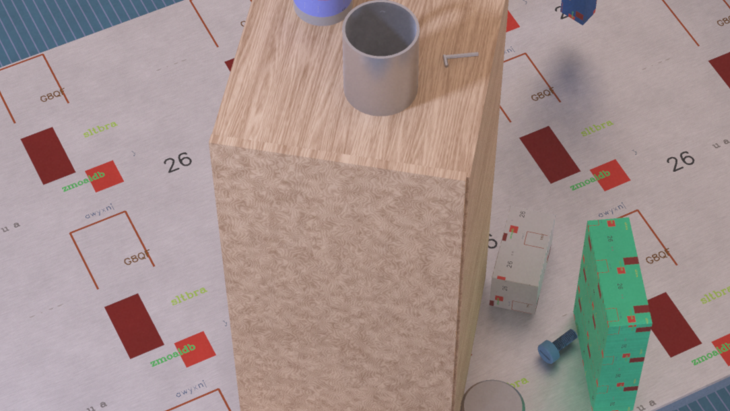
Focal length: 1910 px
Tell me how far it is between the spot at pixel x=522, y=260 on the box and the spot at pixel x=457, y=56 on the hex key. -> 1.9ft
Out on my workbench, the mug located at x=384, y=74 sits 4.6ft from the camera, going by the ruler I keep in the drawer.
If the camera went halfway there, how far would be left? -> 2.3ft
